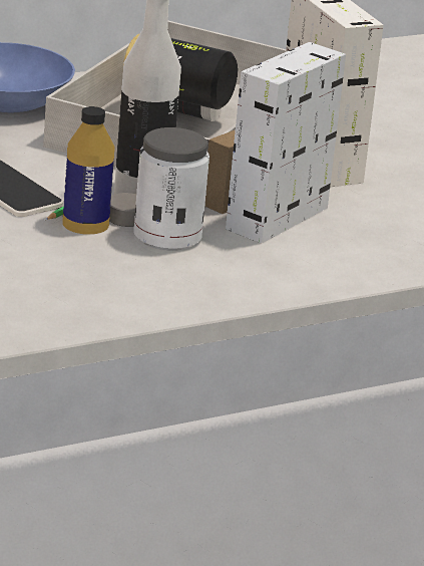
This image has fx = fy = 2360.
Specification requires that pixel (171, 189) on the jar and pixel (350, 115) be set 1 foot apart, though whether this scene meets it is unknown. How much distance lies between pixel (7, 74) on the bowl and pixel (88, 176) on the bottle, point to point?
Straight line: 1.7 feet.
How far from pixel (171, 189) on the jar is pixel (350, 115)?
My estimate is 1.1 feet.
